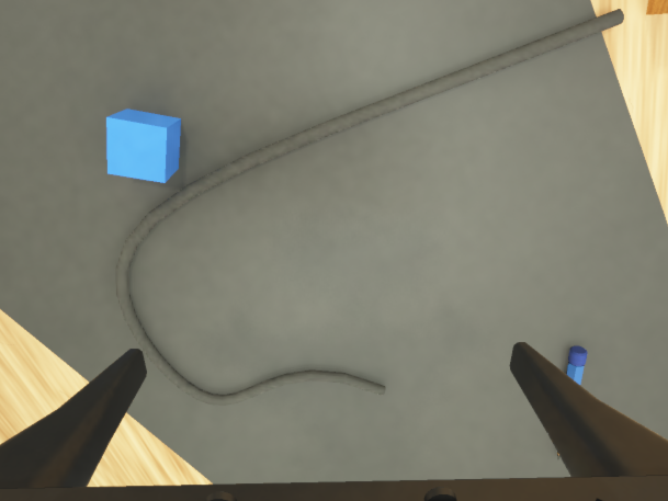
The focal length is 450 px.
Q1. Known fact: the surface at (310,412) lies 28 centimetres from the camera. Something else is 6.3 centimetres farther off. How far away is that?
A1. 34.3 centimetres

